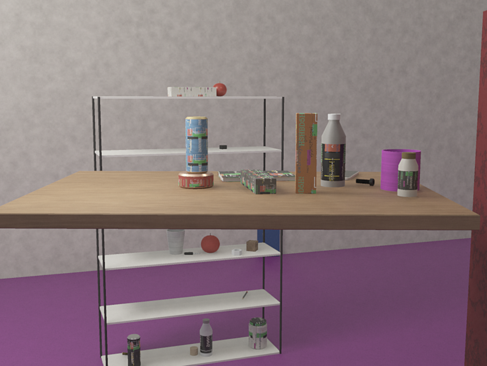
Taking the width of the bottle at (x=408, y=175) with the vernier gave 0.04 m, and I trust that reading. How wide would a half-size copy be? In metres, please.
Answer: 0.02 m.
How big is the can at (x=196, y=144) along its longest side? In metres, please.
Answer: About 0.13 m.
